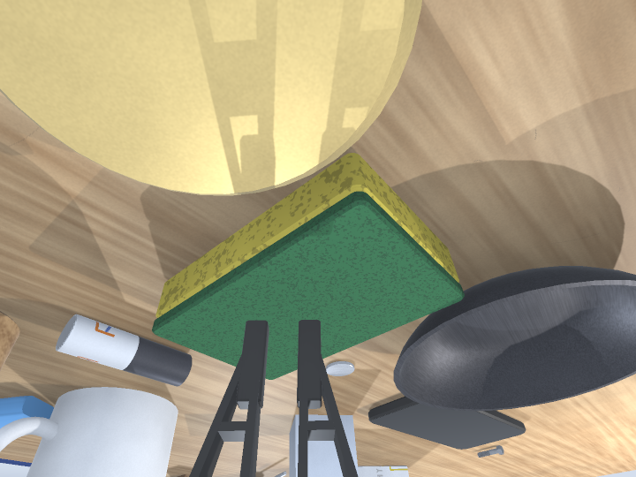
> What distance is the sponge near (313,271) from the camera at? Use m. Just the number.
0.134
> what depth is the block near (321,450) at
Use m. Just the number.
0.299
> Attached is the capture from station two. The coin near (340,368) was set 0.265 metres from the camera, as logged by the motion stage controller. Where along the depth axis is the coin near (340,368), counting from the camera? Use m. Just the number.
0.265
